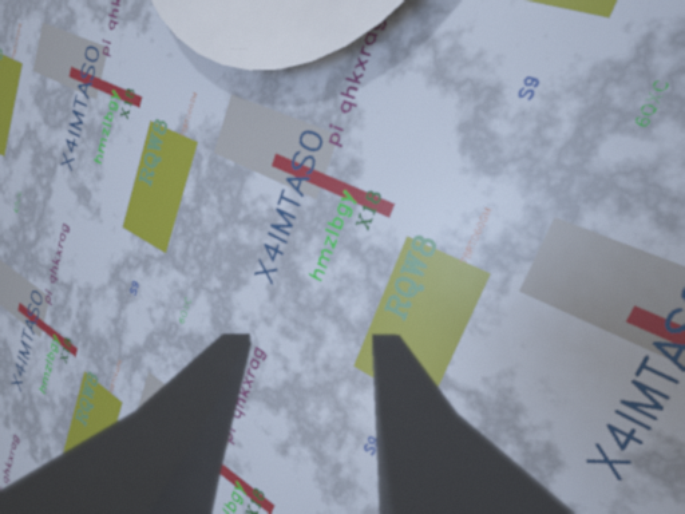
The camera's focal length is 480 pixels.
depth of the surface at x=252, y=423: 32.8 cm.
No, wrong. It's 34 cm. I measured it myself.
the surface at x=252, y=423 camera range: 34 cm.
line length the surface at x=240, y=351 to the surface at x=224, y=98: 26.9 cm.
